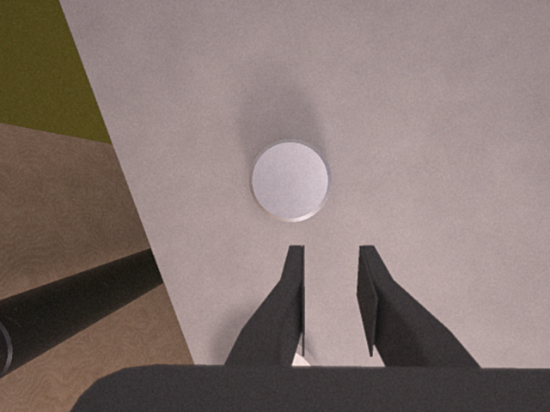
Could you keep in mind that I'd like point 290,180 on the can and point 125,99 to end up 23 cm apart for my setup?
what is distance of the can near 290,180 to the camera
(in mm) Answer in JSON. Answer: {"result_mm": 384}
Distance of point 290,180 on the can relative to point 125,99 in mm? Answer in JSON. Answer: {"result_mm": 217}
